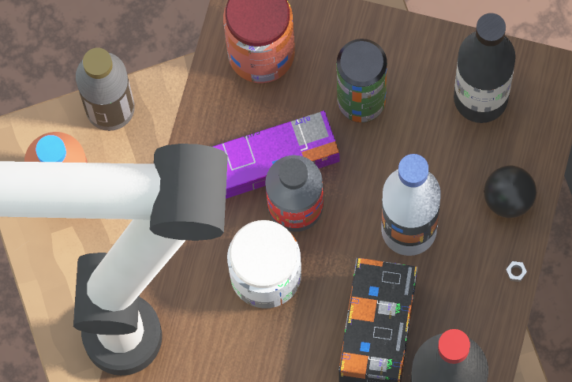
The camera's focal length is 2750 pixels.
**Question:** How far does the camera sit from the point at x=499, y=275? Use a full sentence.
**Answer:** The z-distance from the camera to the point at x=499, y=275 is 2.95 m.

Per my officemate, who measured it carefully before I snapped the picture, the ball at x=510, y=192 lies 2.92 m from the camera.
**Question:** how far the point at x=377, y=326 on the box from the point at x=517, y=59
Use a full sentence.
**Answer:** The distance from the point at x=377, y=326 on the box to the point at x=517, y=59 is 0.36 m.

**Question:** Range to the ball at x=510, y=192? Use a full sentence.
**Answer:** The range from the camera to the ball at x=510, y=192 is 2.92 m.

